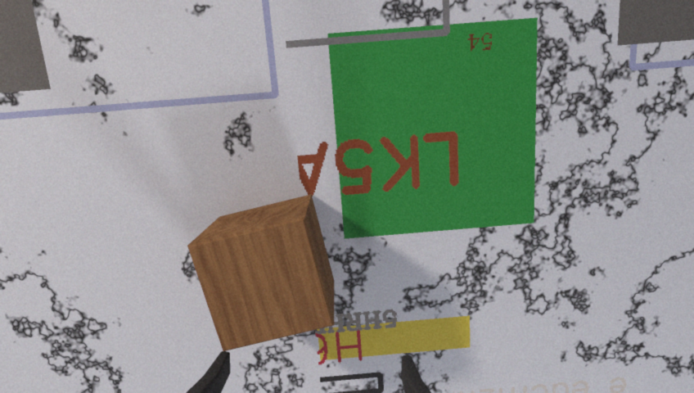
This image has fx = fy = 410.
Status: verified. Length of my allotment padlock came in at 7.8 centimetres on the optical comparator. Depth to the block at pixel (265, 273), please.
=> Maybe 16.3 centimetres.
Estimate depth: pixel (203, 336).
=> Close to 22 centimetres.
